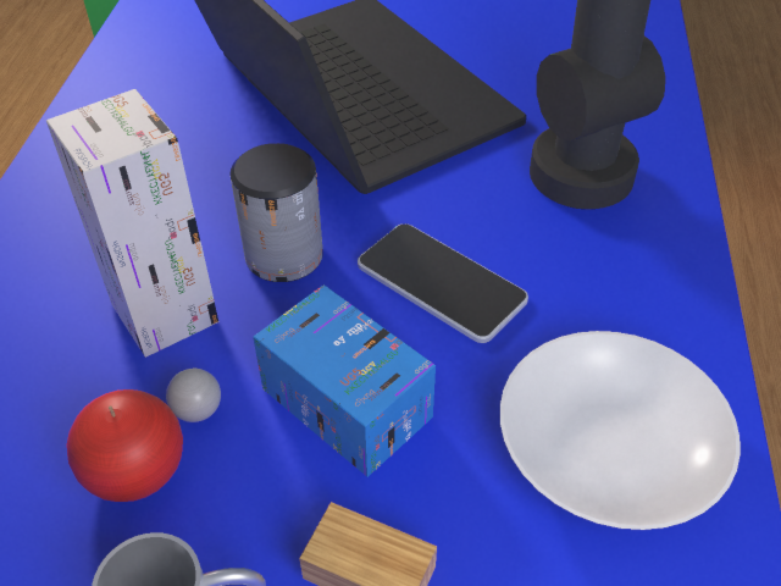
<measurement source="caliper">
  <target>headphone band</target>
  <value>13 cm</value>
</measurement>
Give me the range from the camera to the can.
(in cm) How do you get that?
True size ≈ 12.5 cm
Edges: (270, 143), (282, 280)
Size in the image = √((282 − 270)² + (280 − 143)²) = 138 px
Focal length ≈ 870 px
Distance = focal length × true size / size in the image = 870 × 12.5 / 138 = 78.8 cm
